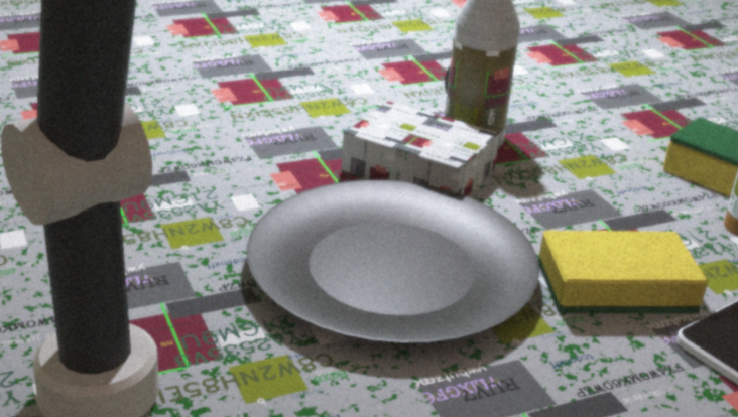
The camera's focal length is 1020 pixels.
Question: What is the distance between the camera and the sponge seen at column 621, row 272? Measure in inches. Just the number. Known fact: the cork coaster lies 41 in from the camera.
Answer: 28.5

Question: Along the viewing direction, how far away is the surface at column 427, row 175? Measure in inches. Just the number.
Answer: 33.3

